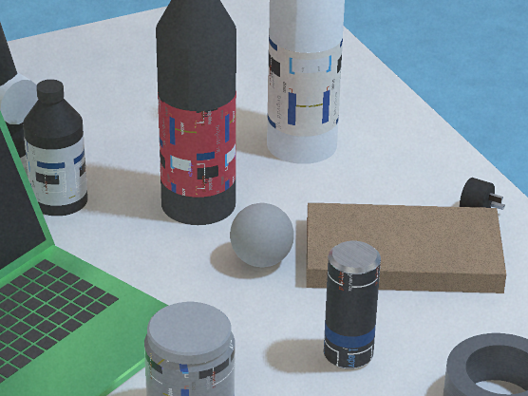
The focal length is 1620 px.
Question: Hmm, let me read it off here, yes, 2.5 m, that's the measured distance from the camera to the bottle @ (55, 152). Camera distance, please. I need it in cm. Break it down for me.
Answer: Depth = 250.0 cm (from the question)
Answer: 250.0 cm
